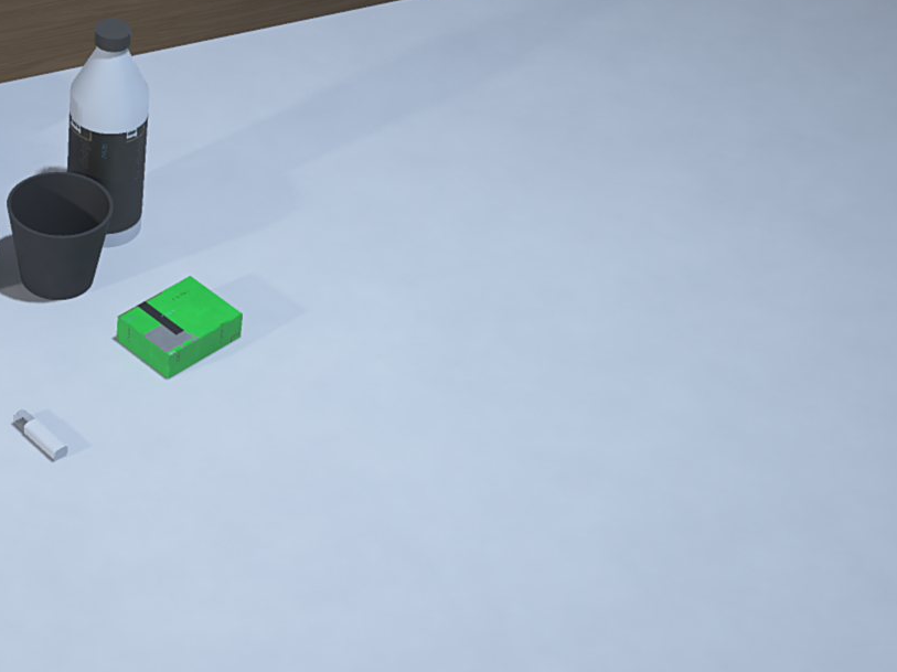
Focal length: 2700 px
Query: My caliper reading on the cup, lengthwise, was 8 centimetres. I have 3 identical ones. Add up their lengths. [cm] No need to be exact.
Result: 24 centimetres
